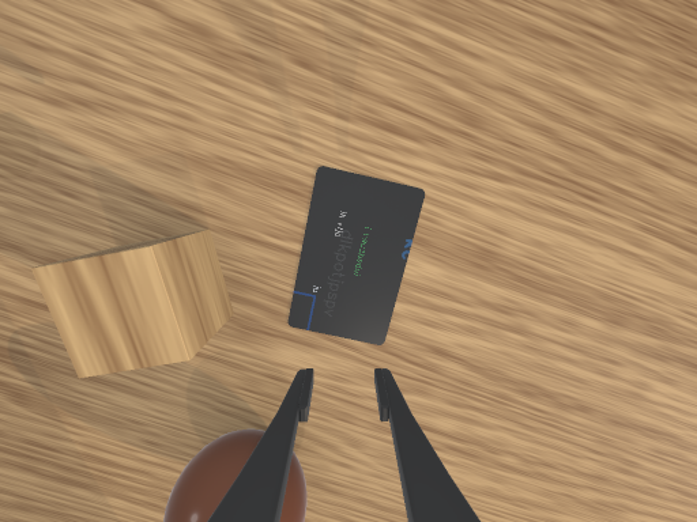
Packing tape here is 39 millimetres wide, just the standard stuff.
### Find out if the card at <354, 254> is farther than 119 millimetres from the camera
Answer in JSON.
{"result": true}

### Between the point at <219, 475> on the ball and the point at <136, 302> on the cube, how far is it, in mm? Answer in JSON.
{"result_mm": 85}

